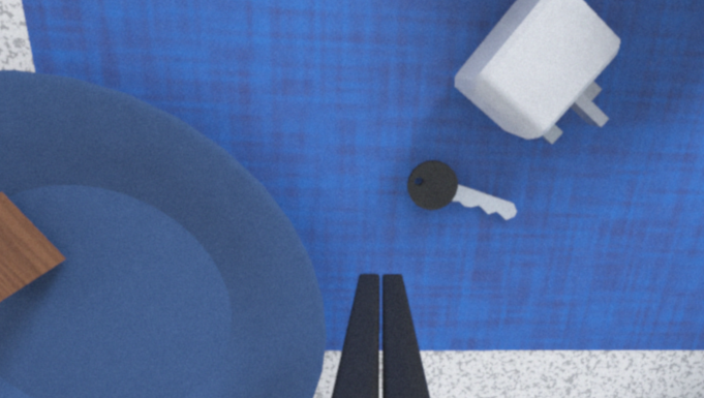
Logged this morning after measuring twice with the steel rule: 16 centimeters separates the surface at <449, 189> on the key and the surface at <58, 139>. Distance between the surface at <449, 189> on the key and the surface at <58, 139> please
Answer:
16 centimeters
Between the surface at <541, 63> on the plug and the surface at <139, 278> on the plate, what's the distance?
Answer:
19.2 centimeters
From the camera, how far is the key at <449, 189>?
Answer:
17.5 centimeters
